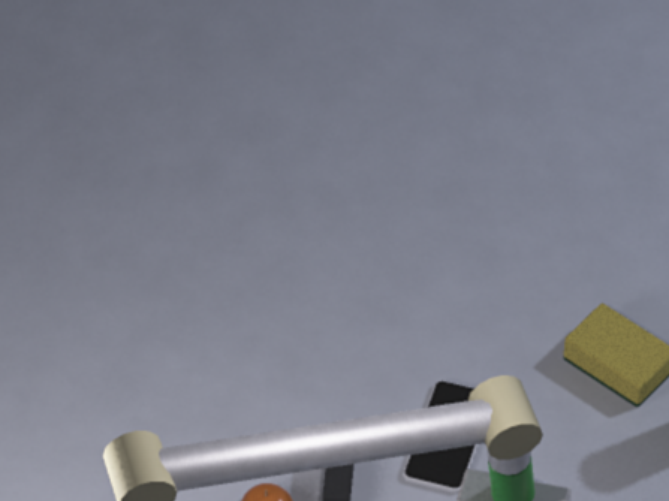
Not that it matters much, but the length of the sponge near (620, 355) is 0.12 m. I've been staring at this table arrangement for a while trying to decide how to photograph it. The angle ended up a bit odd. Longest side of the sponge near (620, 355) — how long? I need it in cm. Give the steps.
Physical span = 12.0 cm (from the question)
There's nothing to calculate: the length is 12.0 cm.
